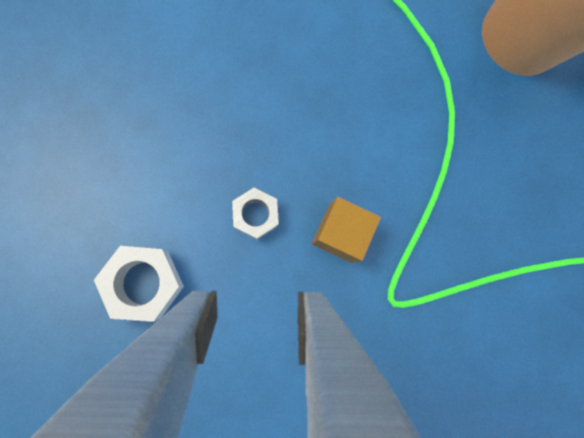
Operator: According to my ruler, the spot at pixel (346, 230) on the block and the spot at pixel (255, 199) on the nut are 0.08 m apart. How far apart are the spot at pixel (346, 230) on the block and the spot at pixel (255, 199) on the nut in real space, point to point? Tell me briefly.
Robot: Straight line: 0.08 m.
